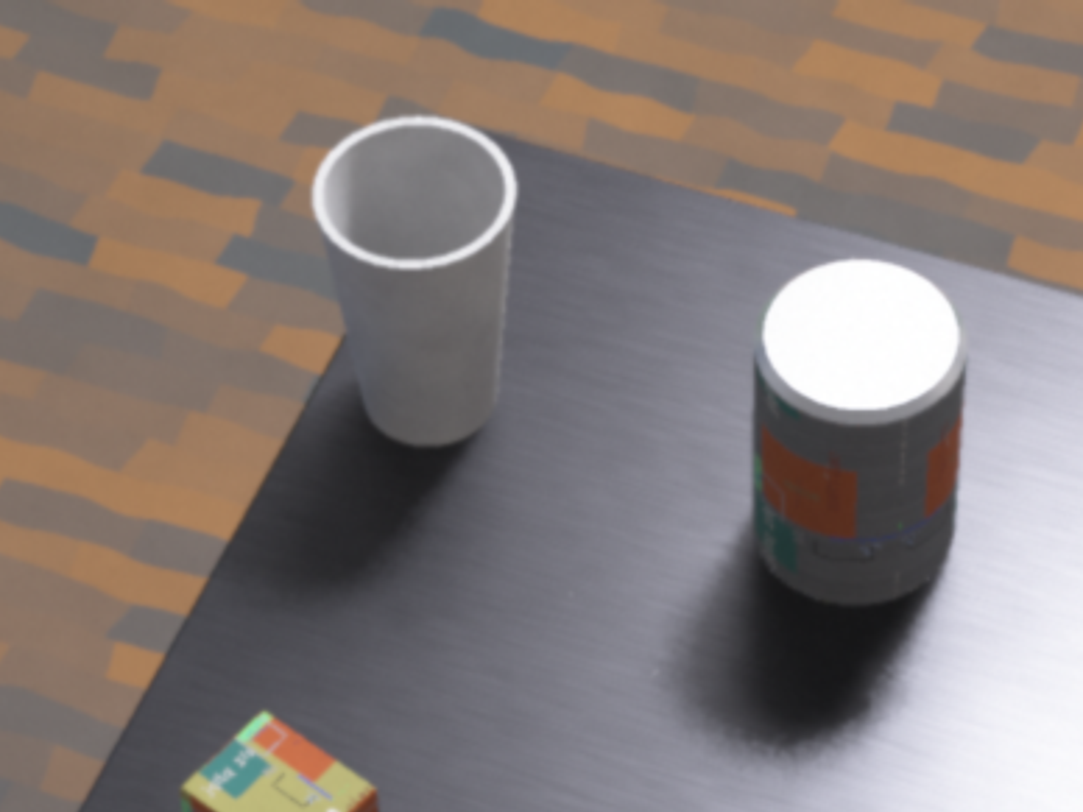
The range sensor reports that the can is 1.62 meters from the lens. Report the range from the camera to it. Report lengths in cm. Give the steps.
Distance from the camera = 162.0 cm (as stated)
So the depth is 162.0 cm.
